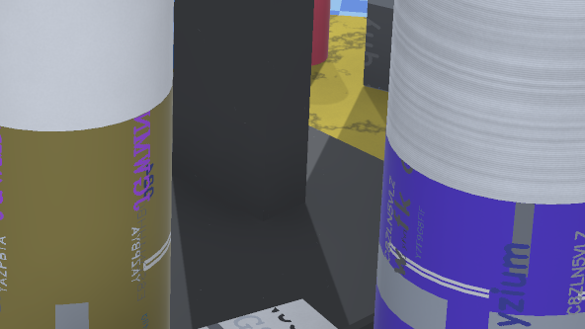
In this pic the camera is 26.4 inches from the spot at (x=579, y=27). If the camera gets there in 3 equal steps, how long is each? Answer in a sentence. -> It works out to 8.8 inches.
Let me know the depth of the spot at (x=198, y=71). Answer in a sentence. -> The camera is 38.7 inches from the spot at (x=198, y=71).
